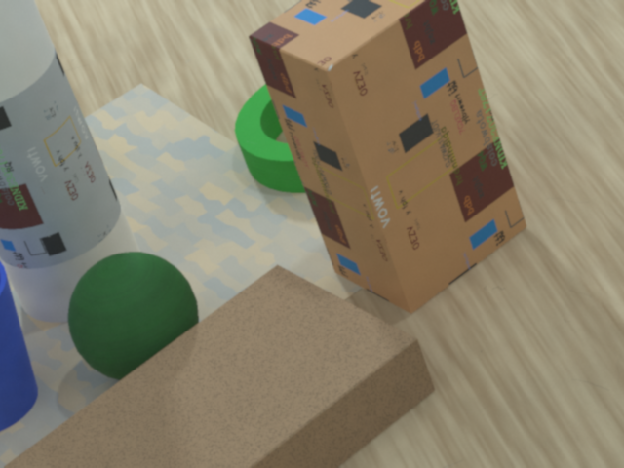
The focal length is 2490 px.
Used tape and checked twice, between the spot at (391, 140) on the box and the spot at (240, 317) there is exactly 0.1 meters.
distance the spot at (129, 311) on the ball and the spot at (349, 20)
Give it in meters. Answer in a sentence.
From the spot at (129, 311) on the ball to the spot at (349, 20) it is 0.15 meters.
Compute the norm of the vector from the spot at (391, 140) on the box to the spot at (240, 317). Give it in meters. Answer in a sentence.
The 3D distance between the spot at (391, 140) on the box and the spot at (240, 317) comes to 0.1 meters.
